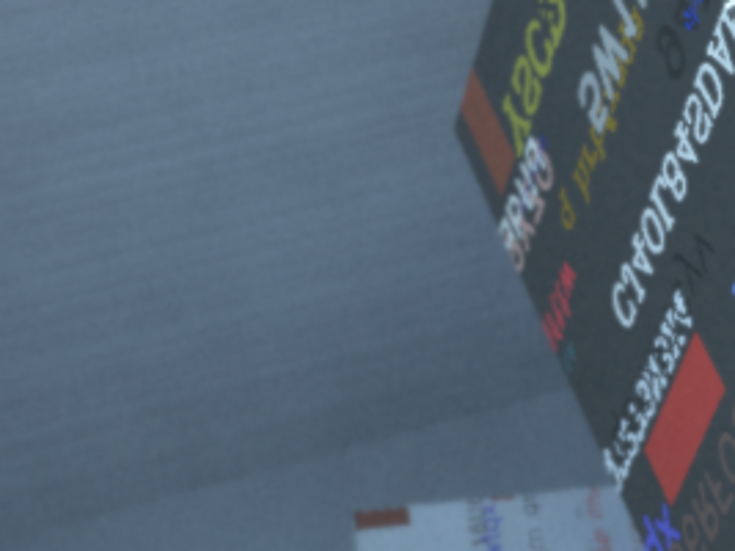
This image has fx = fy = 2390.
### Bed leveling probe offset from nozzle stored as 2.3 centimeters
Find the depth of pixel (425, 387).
About 47.3 centimeters.

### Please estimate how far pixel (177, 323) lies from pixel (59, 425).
About 3.4 centimeters.

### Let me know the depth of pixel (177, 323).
About 42.6 centimeters.

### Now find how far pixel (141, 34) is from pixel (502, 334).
About 13.3 centimeters.

